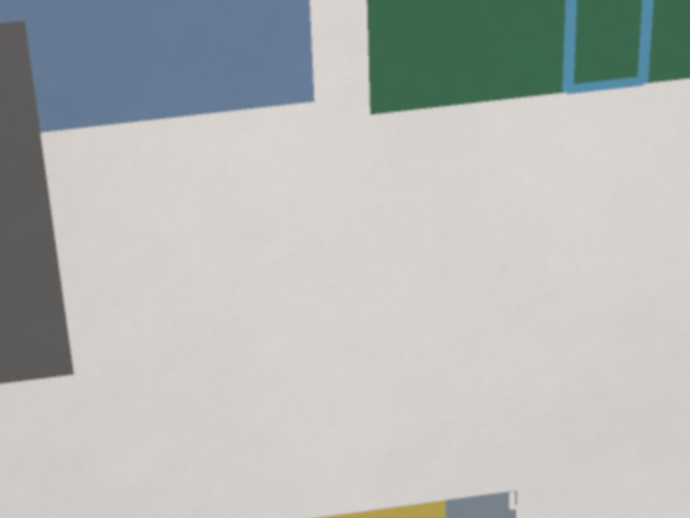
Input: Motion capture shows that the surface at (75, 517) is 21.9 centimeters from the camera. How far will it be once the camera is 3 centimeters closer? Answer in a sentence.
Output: It works out to 18.9 centimeters.
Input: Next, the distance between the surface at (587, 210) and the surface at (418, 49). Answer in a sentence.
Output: It comes to 2.5 centimeters.
